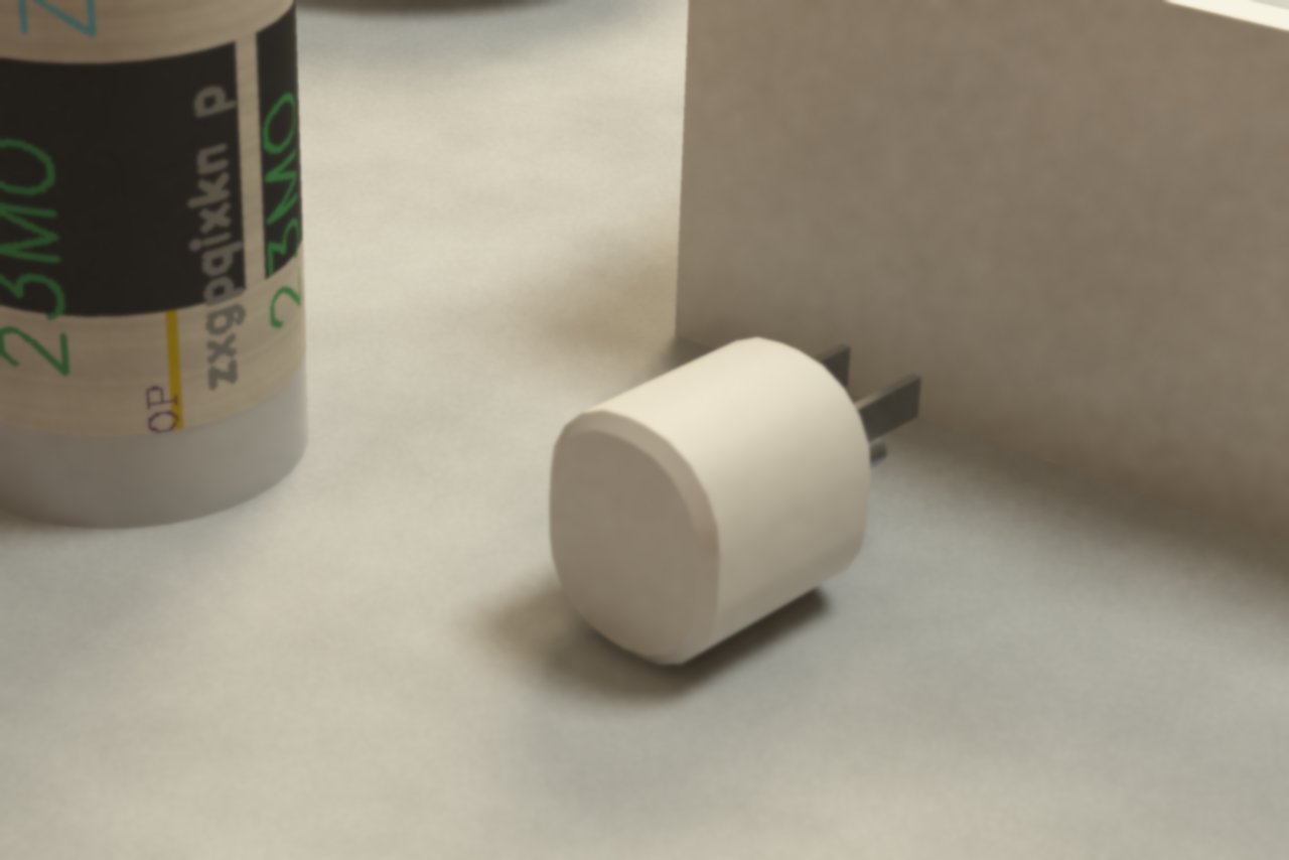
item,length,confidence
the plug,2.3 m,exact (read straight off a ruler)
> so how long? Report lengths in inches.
Roughly 2.3 in. The 2.3 m figure must have the wrong number or unit.
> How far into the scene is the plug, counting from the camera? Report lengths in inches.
about 13.5 in
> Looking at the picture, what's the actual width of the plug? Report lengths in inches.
about 1.3 in
